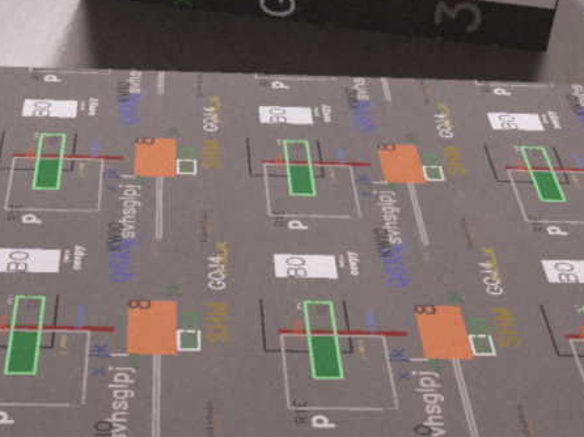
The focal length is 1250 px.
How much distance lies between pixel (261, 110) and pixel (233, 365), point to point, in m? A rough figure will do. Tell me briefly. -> About 0.09 metres apart.
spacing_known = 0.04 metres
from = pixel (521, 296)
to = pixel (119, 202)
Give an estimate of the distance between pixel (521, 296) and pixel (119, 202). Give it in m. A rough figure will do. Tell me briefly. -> Using the given value, 0.04 metres.
